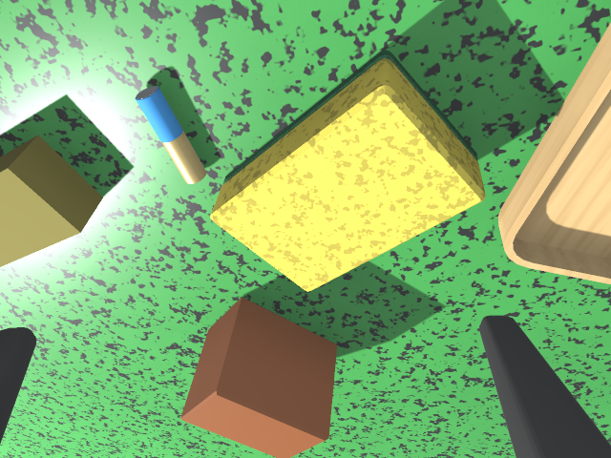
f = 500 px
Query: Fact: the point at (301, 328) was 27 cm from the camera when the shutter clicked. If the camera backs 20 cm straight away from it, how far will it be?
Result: 47 cm
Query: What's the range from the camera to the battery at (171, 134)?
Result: ~18.4 cm
